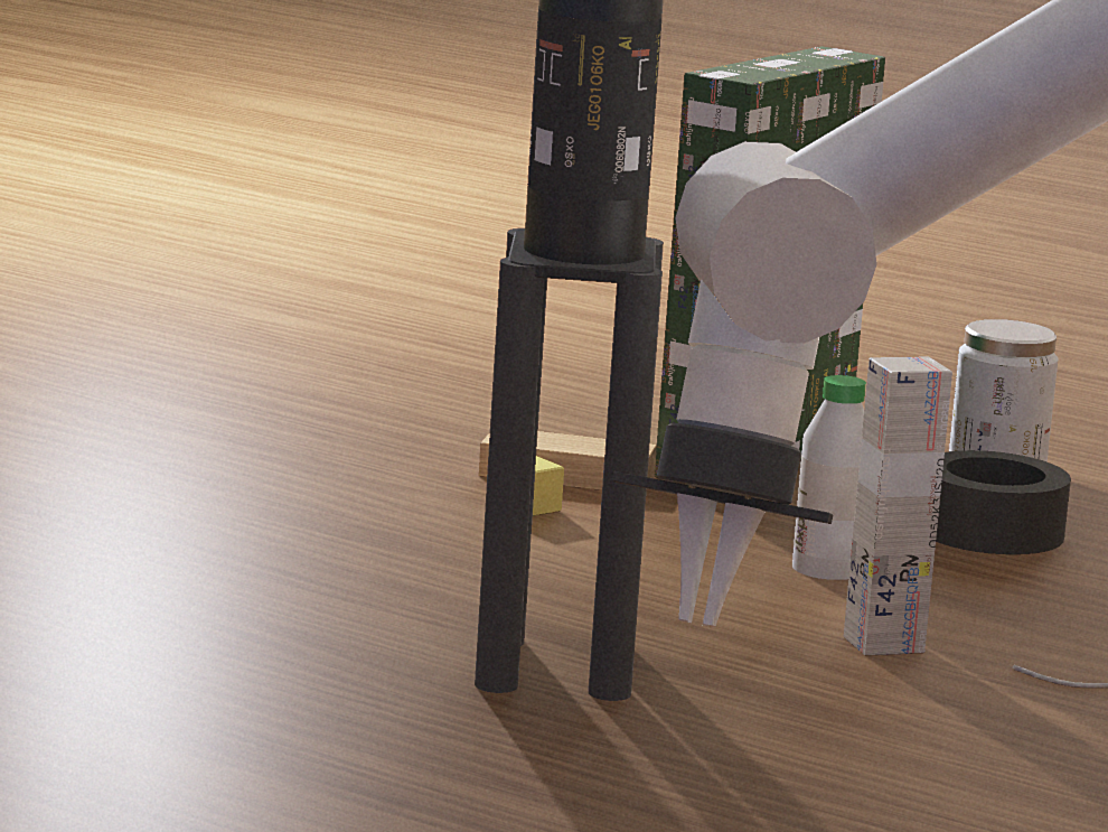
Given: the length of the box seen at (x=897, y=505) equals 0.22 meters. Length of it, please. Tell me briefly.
0.22 meters.

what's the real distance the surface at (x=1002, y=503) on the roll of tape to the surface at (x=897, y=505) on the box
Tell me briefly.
0.3 meters

